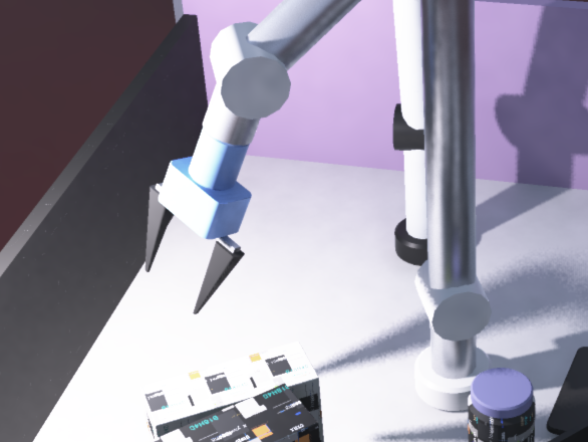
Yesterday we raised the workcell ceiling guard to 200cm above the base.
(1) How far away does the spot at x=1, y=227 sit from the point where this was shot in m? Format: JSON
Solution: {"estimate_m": 3.17}
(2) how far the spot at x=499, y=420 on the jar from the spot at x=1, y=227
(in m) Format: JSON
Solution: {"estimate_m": 1.96}
